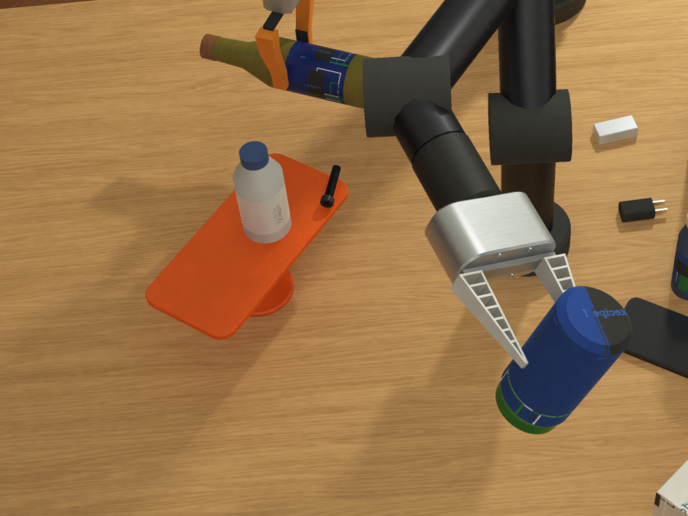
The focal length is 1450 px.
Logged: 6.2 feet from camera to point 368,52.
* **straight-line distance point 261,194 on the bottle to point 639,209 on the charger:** 1.5 feet
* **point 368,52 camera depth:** 6.2 feet
